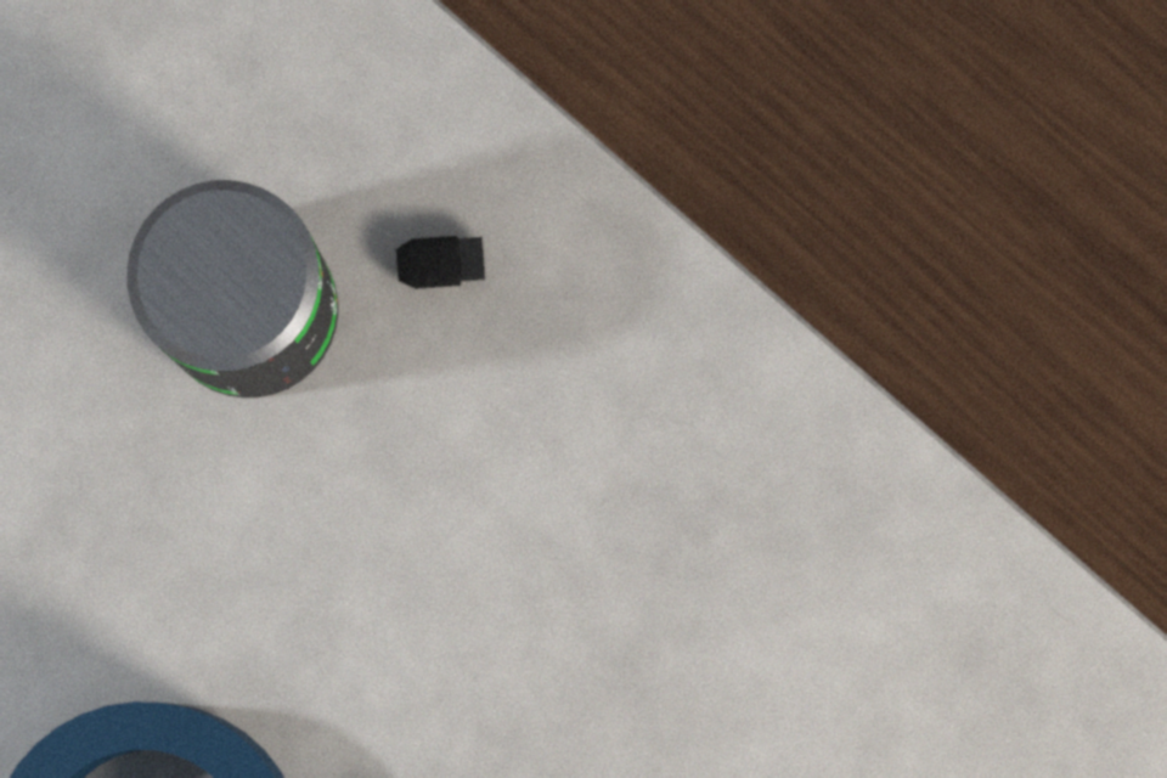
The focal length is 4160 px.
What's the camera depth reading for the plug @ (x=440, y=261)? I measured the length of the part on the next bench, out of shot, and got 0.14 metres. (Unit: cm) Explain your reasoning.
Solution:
True span ≈ 3.2 cm
Edge pixels: (396, 265), (482, 258)
Span in the image = sqrt((482 - 396)^2 + (265 - 258)^2) = 86 px
Distance from the camera = focal length * true span / span in the image = 4160 * 3.2 / 86 = 154.8 cm
